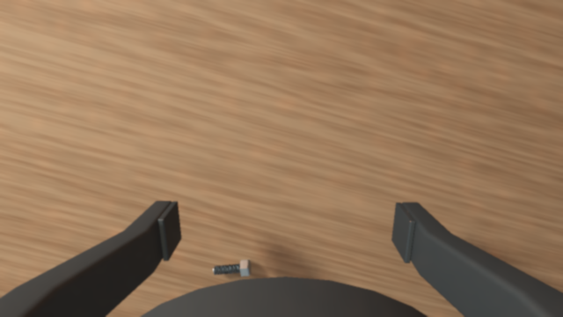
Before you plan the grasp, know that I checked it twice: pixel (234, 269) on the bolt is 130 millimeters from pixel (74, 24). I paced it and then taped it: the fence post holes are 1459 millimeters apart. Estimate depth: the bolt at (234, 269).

The camera is 155 millimeters from the bolt at (234, 269).

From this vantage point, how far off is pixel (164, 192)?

152 millimeters from the camera.

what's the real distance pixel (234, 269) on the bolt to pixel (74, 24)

I get 130 millimeters.

